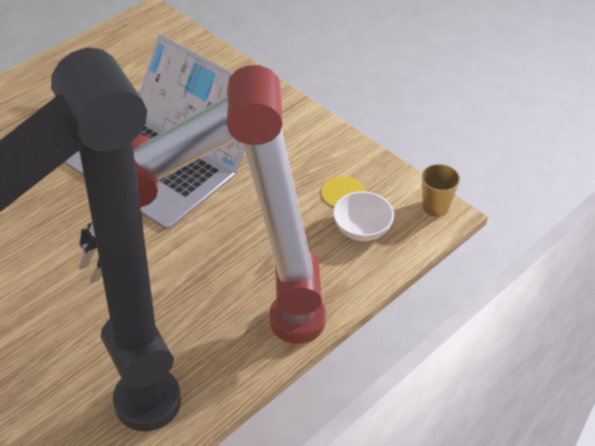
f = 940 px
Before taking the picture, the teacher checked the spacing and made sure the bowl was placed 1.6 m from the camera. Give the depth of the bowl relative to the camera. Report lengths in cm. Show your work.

Depth ≈ 160.0 cm (as stated)
No estimate is needed, so the answer is 160.0 cm.
